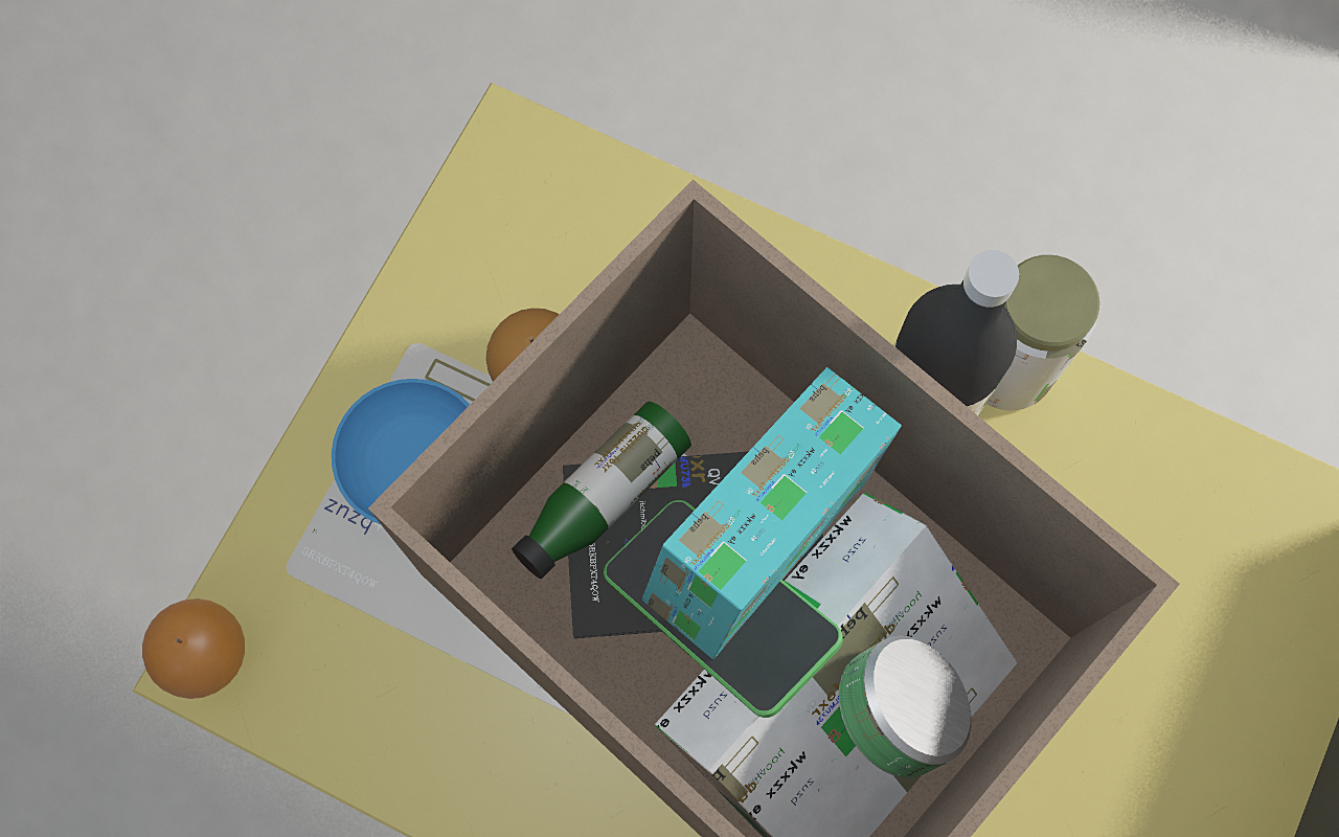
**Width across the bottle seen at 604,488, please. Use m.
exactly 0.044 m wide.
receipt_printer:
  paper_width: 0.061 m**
0.044 m

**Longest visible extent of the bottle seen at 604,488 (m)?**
about 0.148 m

